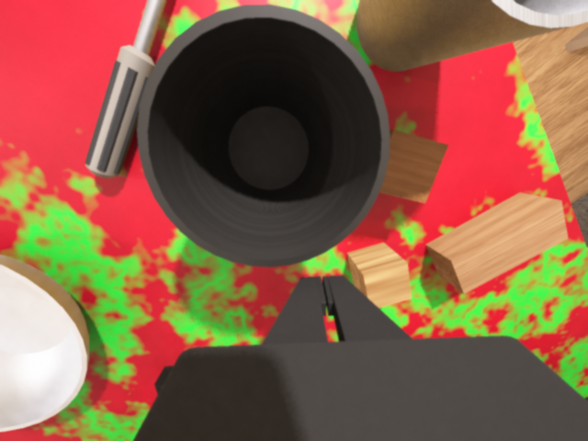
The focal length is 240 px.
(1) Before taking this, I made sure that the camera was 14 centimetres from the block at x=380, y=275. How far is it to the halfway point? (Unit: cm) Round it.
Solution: 7
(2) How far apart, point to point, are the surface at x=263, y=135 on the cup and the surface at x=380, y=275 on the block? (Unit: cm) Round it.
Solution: 11
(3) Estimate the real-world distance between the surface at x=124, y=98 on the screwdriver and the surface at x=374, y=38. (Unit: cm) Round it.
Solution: 12
